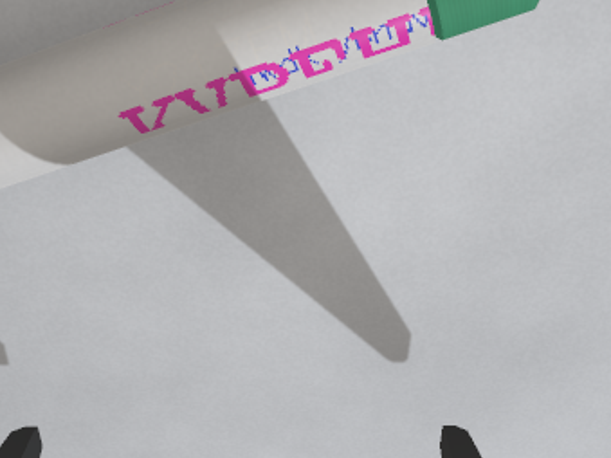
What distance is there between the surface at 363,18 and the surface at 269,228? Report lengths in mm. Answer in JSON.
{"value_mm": 48}

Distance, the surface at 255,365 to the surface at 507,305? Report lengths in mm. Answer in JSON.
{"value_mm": 50}

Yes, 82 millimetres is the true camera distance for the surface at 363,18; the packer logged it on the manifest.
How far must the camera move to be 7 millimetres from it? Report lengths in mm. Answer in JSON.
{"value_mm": 75}

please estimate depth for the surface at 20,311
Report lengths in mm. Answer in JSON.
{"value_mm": 130}

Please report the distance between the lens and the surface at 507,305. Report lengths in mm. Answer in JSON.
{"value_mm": 131}

